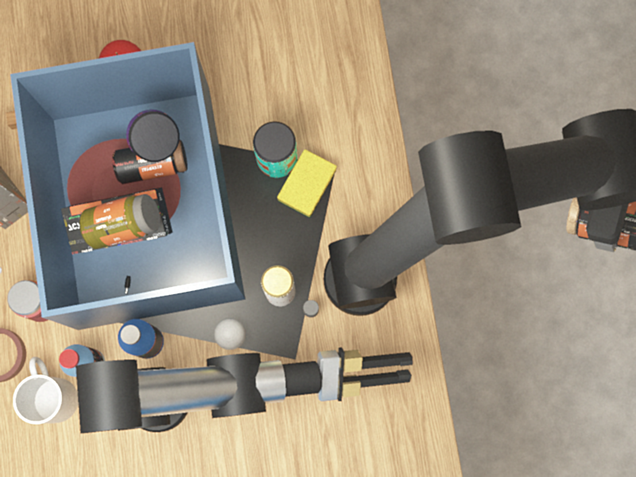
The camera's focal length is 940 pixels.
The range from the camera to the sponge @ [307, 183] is 5.5 feet.
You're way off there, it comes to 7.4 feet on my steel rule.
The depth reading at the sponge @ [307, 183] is 7.4 feet.
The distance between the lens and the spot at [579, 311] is 10.6 feet.
